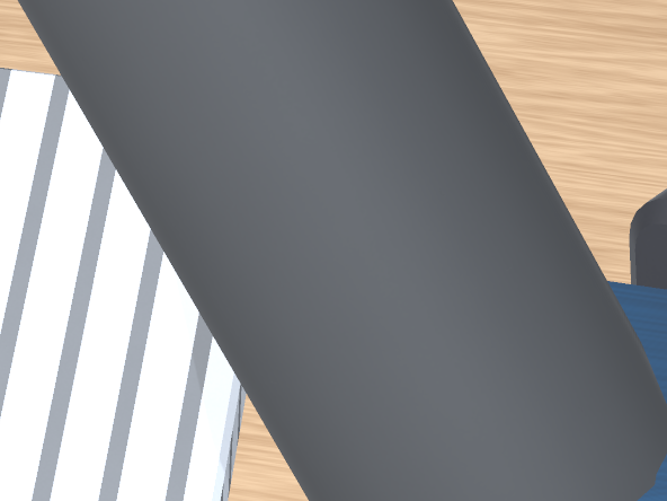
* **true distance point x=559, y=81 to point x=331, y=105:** 65.2 inches
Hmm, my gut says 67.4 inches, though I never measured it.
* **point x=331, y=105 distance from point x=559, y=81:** 65.2 inches
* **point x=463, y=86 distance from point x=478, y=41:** 65 inches
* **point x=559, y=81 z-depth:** 95.3 inches
